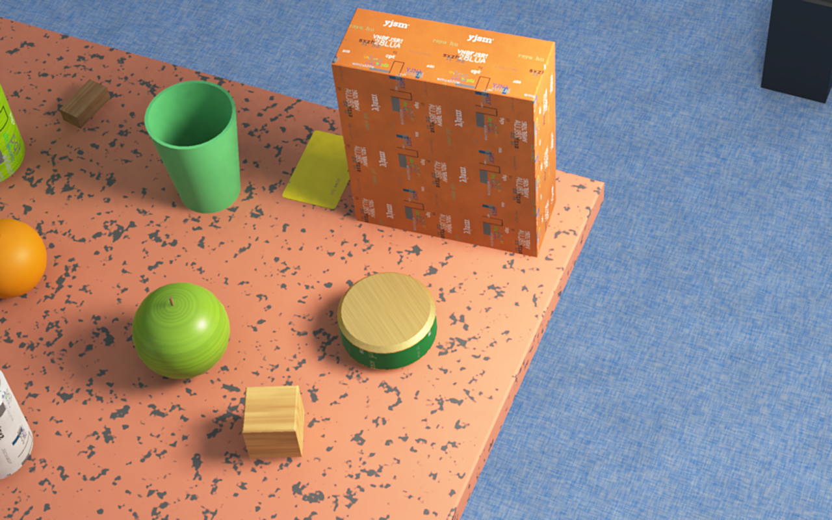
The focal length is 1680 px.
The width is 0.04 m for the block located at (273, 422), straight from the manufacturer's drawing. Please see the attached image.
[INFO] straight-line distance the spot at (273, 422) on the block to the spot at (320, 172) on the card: 0.24 m
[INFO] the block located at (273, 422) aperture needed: 0.04 m
